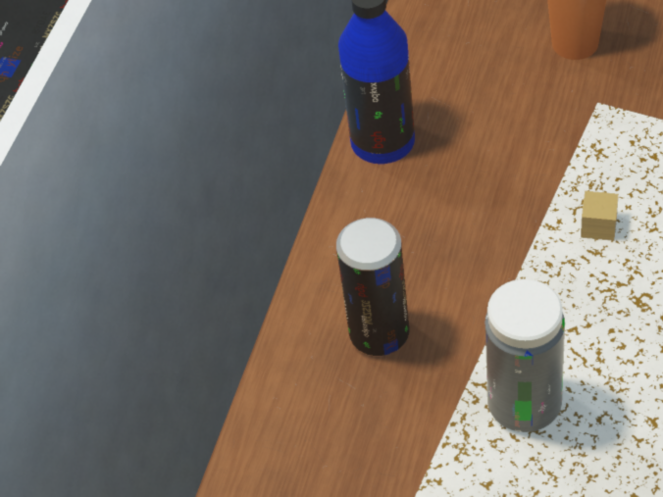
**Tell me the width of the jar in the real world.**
0.06 m

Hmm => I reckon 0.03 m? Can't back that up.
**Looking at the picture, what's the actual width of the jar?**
0.06 m

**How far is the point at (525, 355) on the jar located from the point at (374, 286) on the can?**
0.15 m

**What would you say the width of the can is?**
0.05 m

